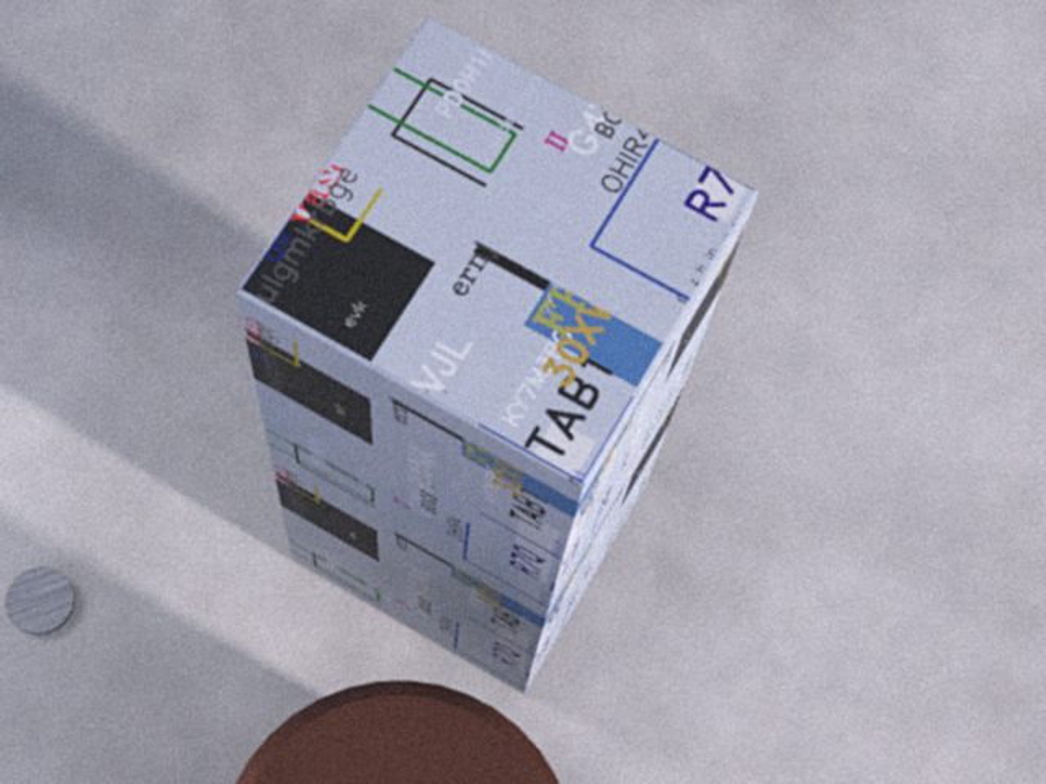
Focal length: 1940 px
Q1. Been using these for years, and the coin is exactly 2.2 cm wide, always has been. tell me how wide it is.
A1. 2.2 cm

